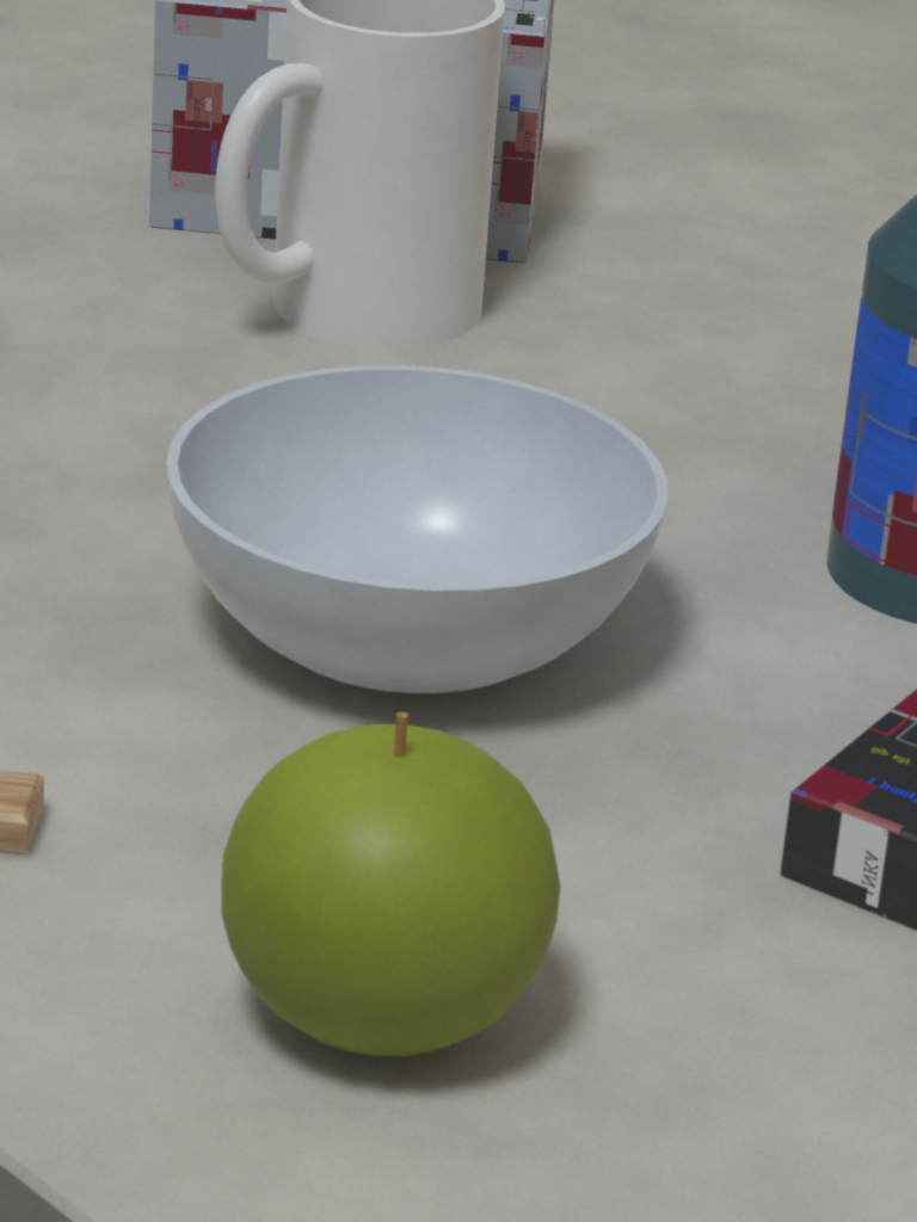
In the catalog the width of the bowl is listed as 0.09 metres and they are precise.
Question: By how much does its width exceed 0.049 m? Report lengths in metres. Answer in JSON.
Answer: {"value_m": 0.041}

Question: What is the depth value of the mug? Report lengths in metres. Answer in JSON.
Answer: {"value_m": 0.794}

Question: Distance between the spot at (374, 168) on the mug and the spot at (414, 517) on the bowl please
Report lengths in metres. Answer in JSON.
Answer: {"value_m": 0.11}

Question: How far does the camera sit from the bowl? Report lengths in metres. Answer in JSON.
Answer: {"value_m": 0.72}

